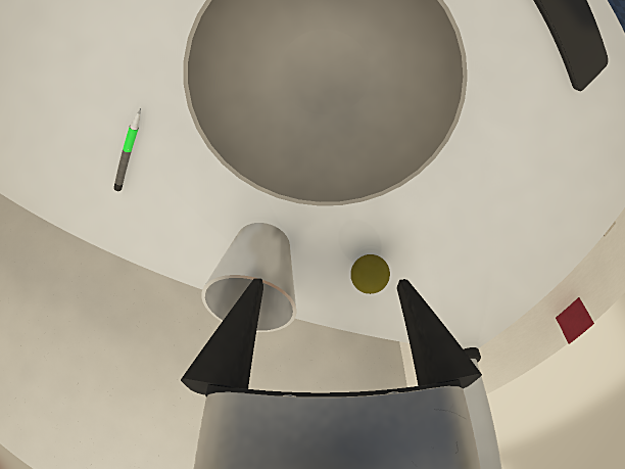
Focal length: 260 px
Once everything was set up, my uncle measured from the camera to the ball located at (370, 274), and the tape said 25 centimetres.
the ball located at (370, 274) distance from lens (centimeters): 25
